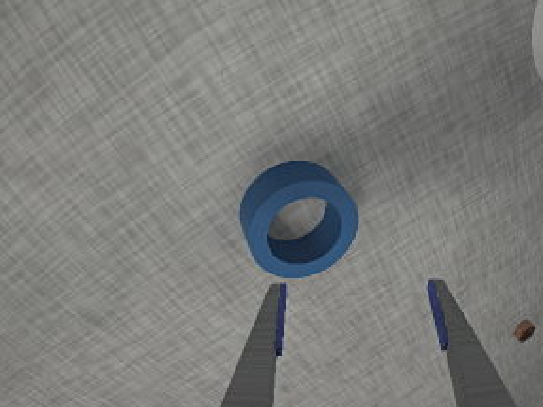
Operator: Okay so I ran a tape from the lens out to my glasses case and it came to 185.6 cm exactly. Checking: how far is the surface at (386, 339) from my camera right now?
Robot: 26.1 cm
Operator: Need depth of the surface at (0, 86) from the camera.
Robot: 14.1 cm
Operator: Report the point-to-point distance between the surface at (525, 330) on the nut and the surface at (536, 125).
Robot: 17.1 cm
